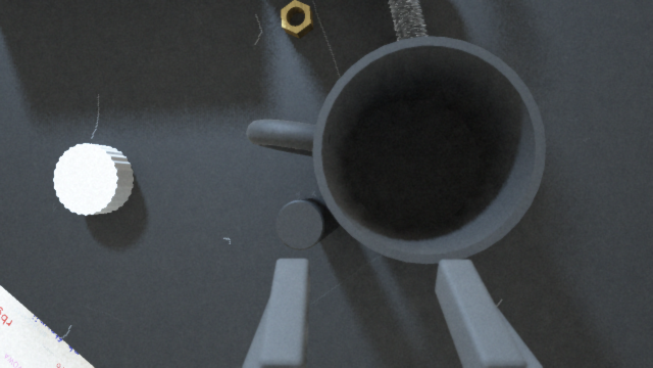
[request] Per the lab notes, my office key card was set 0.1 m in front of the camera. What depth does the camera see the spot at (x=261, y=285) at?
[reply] 0.237 m.
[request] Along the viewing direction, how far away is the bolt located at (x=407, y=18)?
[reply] 0.199 m.
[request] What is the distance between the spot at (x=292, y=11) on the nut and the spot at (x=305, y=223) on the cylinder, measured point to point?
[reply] 0.129 m.
